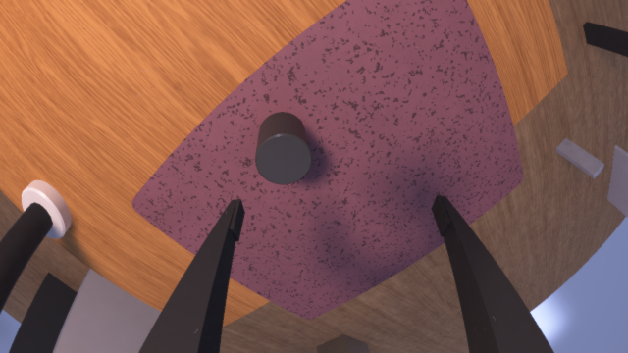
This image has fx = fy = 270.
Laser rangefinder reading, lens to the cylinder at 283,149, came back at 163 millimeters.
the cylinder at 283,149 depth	163 millimeters
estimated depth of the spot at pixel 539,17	171 millimeters
